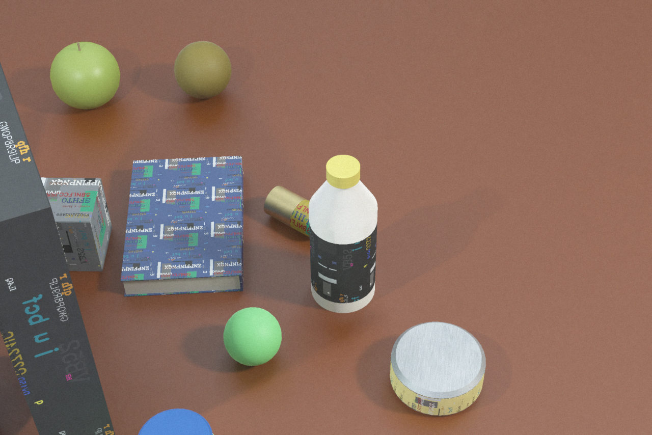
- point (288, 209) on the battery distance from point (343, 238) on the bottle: 148 mm.
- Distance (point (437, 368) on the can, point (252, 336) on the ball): 168 mm.
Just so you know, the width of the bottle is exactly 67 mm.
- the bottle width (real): 67 mm.
